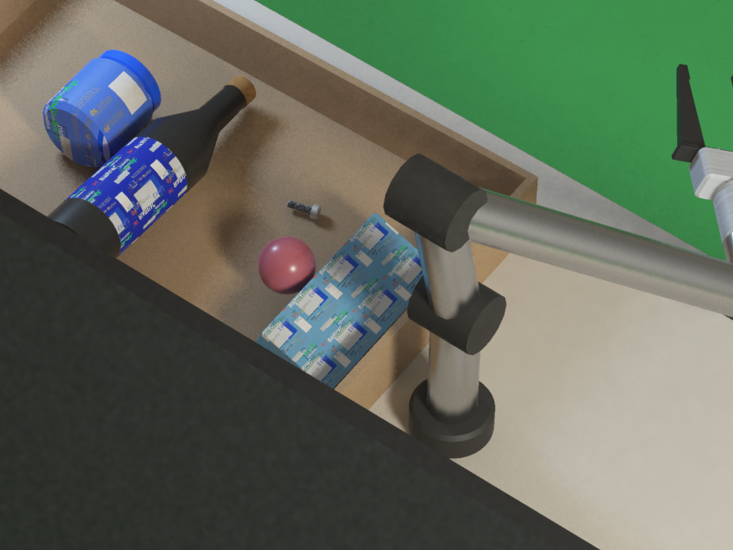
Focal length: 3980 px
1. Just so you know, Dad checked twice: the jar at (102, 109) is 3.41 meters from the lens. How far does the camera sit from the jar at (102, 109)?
3.41 meters
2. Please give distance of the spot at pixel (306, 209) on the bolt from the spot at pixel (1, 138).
0.28 meters
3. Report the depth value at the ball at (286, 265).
3.31 meters
